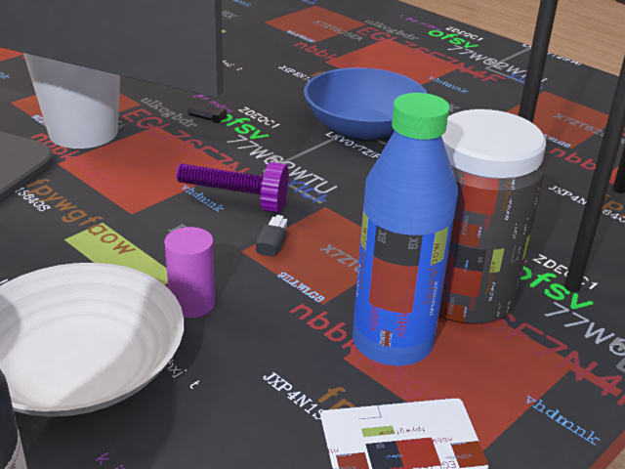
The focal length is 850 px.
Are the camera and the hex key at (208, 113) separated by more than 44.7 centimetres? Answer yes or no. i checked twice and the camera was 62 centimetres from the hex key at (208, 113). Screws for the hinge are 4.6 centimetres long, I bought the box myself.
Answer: Yes
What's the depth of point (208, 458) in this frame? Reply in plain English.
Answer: Depth: 36.5 centimetres.
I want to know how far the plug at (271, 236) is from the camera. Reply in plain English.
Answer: The depth is 48.6 centimetres.
